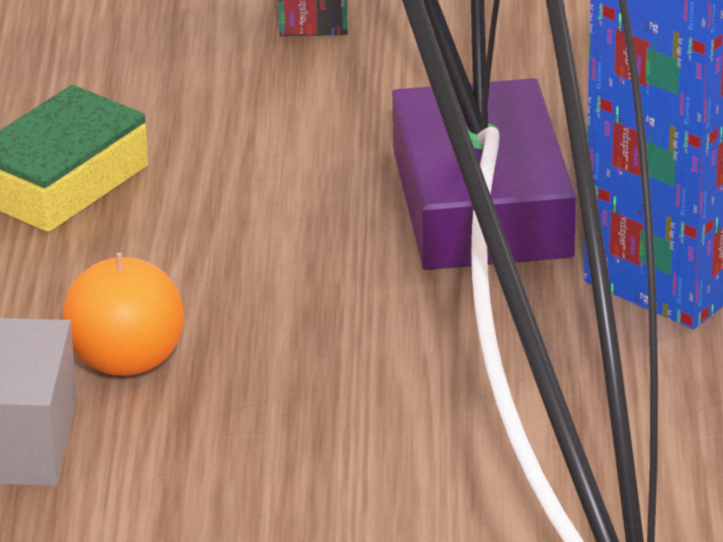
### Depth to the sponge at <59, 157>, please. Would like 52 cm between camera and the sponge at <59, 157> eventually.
187 cm

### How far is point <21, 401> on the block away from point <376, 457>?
18 cm

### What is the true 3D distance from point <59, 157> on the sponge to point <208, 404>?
20 cm

